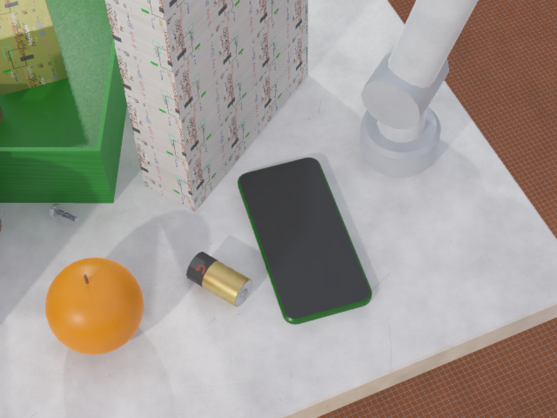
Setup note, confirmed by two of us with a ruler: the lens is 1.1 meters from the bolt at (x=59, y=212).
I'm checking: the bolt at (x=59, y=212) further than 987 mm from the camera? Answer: Yes.
